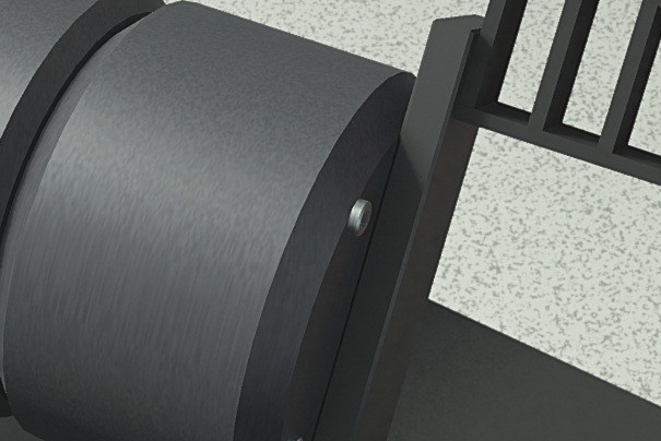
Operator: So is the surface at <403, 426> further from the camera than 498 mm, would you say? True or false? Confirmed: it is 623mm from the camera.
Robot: true
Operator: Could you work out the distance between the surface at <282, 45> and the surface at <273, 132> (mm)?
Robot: 28 mm
